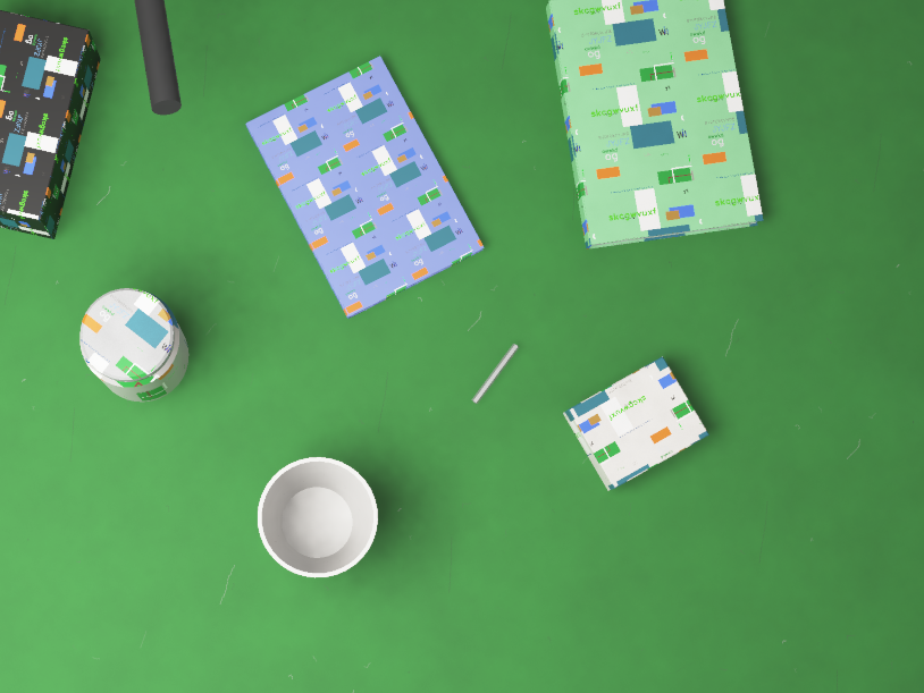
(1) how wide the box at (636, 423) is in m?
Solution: Approximately 0.09m.
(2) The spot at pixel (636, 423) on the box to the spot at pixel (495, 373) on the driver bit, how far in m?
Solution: It's about 0.12m.
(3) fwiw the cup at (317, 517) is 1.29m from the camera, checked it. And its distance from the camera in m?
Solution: The camera is 1.29m from the cup at (317, 517).
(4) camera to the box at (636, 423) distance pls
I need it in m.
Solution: That's 1.27m.
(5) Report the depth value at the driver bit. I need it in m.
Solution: The camera is 1.3m from the driver bit.
